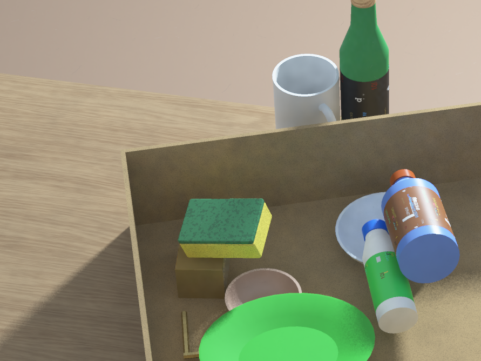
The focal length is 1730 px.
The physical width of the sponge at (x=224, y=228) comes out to 0.07 metres.
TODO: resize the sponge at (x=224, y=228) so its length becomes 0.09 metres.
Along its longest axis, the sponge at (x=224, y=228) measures 0.1 metres.
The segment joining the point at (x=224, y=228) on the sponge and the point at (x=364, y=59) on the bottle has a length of 0.29 metres.
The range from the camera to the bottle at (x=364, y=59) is 2.05 metres.
